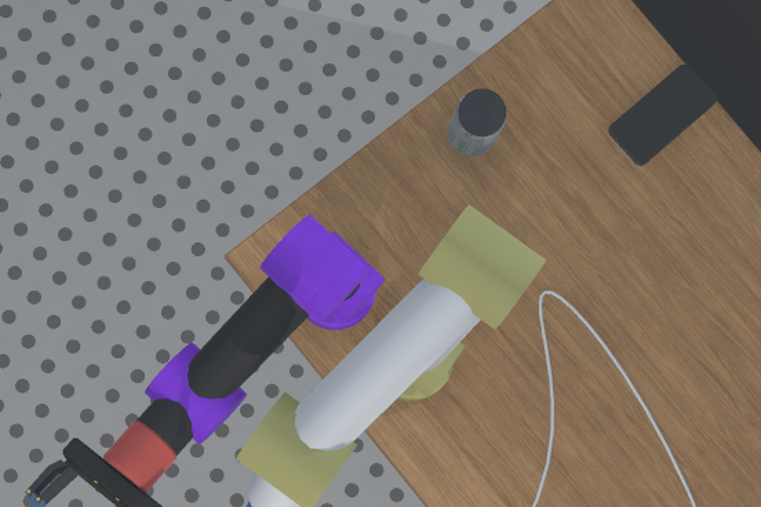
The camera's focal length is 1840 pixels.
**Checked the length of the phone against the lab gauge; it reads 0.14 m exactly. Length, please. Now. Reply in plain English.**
It's 0.14 m, as stated.

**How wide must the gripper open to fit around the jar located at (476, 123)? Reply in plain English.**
0.06 m wide.

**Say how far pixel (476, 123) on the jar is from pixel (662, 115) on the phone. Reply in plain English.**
0.29 m

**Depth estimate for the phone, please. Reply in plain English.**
2.45 m from the camera.

